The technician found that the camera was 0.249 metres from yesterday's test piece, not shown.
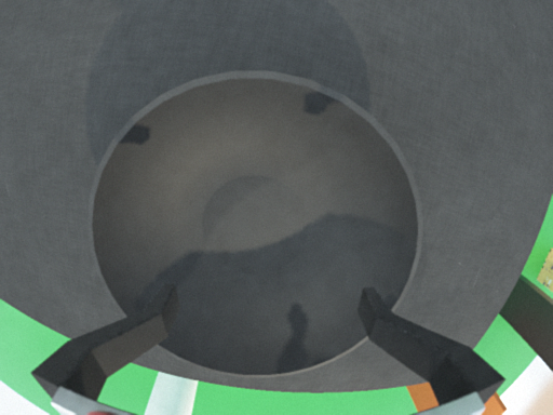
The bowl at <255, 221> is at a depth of 0.156 metres.
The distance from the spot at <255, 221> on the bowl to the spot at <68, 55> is 0.181 metres.
